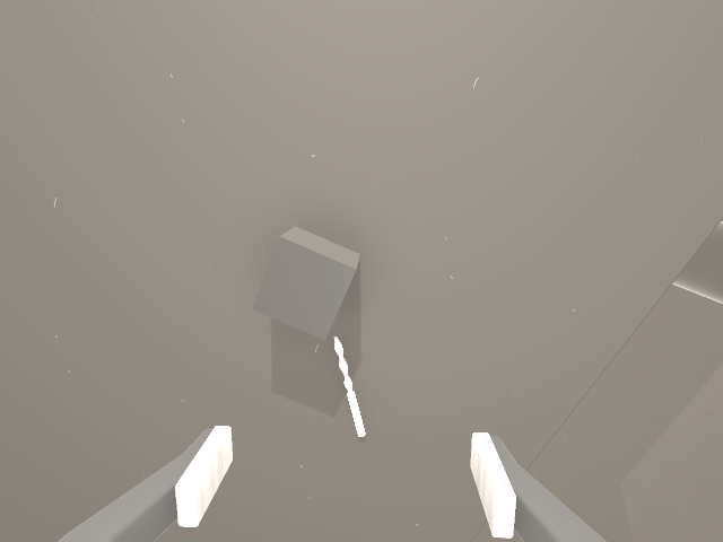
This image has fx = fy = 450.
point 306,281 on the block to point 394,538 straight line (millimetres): 236
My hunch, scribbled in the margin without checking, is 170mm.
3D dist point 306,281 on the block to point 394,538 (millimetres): 236
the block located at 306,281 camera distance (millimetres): 263
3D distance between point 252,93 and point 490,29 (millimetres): 154
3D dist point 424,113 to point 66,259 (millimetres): 269
